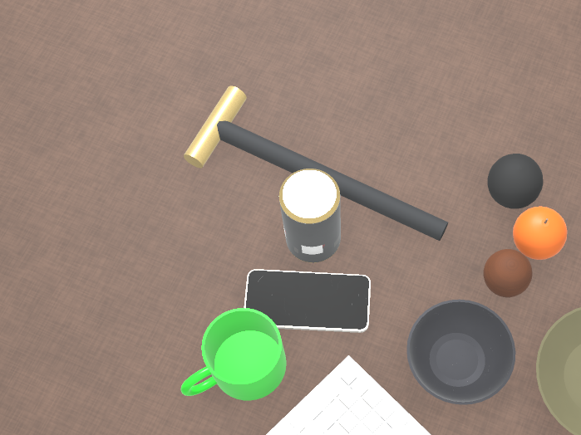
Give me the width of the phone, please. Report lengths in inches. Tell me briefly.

In reality, the phone is 2.7in wide.

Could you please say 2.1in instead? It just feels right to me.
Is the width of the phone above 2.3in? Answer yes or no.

yes

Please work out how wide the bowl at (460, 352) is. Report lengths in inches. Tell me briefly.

Edge to edge, the bowl at (460, 352) spans 4.8in.

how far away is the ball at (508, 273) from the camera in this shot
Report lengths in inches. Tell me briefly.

The scene depth at the ball at (508, 273) is 38.3in.

